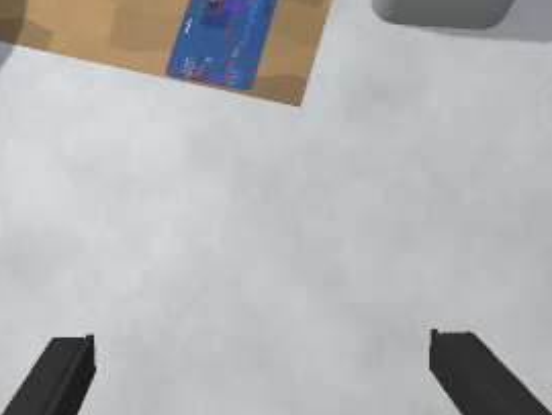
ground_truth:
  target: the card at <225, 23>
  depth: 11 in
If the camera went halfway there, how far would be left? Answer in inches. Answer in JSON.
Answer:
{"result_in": 5.5}
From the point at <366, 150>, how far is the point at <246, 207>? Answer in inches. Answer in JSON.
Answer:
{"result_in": 2.4}
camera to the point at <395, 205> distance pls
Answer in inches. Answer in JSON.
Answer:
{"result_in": 9.9}
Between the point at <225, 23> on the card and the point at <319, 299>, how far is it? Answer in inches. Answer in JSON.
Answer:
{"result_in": 5.8}
